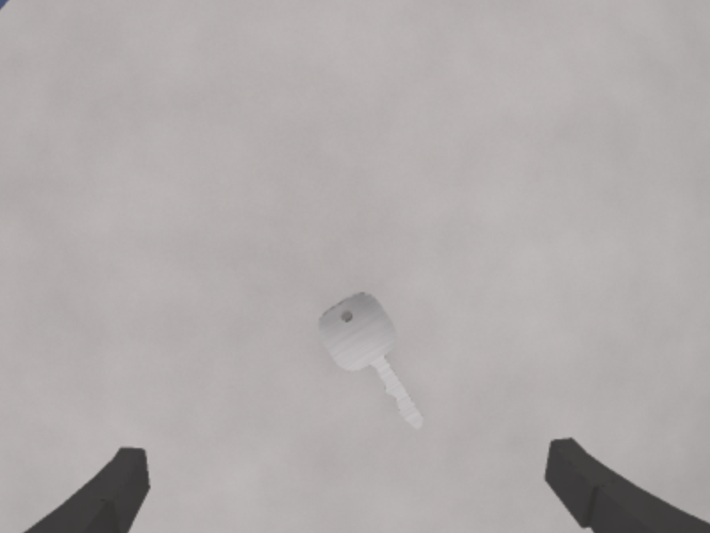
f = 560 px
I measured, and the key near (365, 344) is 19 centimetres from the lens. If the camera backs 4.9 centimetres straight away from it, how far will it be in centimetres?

23.9 centimetres.

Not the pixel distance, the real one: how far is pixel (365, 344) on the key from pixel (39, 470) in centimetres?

14.2 centimetres.

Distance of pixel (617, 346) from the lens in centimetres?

20.3 centimetres.

